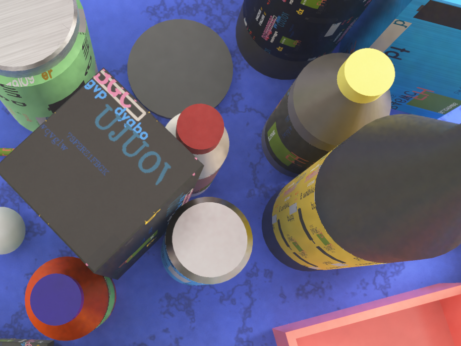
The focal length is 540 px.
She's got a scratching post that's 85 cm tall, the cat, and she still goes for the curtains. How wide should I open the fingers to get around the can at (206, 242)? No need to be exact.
5 cm
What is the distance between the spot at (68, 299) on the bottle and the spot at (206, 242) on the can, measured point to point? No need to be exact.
9 cm
